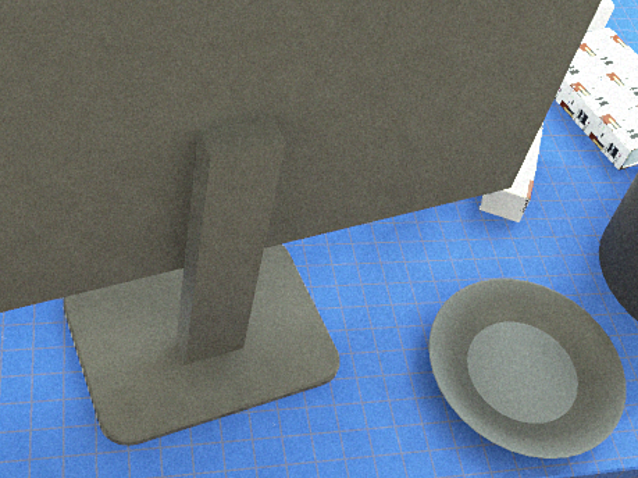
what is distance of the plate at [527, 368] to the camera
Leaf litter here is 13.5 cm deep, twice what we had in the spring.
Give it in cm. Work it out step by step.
Physical size ≈ 19.3 cm
Edges: (439, 309), (615, 426)
Apparent size = √((615 − 439)² + (426 − 309)²) = 211 px
Focal length ≈ 940 px
Depth = focal length × physical size ÷ apparent size = 940 × 19.3 ÷ 211 = 86.0 cm
